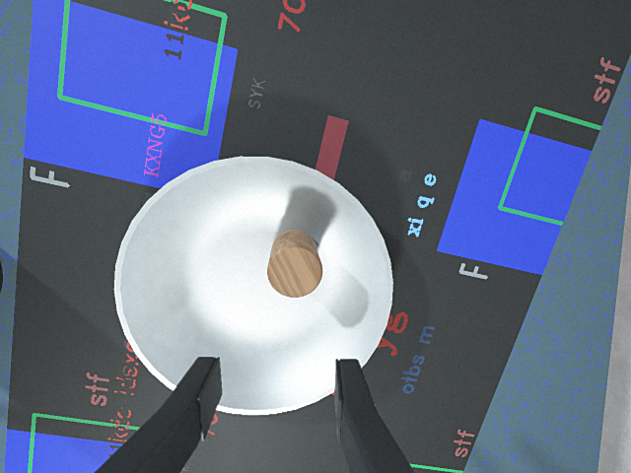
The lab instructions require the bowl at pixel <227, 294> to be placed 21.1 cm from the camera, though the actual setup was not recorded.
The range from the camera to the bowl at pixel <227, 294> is 19.4 cm.
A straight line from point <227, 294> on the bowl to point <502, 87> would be 19.9 cm long.
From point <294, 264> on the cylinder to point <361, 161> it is 7.5 cm.
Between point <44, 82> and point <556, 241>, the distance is 30.8 cm.
